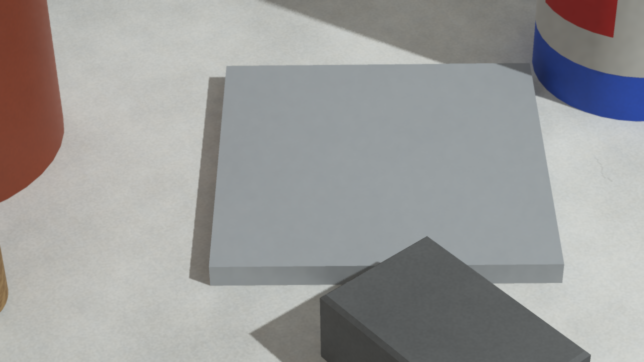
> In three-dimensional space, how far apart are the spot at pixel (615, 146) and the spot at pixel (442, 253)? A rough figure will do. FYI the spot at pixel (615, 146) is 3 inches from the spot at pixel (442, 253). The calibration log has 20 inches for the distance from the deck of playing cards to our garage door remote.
3 inches
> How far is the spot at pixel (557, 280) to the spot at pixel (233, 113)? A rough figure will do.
4 inches
